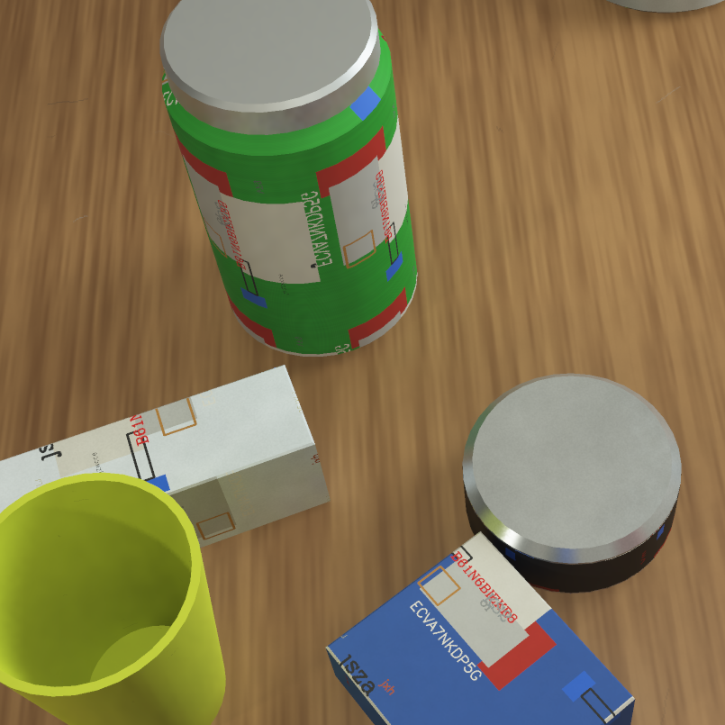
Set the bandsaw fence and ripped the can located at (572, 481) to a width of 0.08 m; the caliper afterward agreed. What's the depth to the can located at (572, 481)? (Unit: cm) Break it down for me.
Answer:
True size = 8.0 cm (as stated)
Edge pixels: (464, 489), (680, 477)
Size in pixels = sqrt((680 - 464)^2 + (489 - 477)^2) = 216 px
Focal length ≈ 1320 px
Distance from the camera = focal length * true size / size in pixels = 1320 * 8.0 / 216 = 48.9 cm
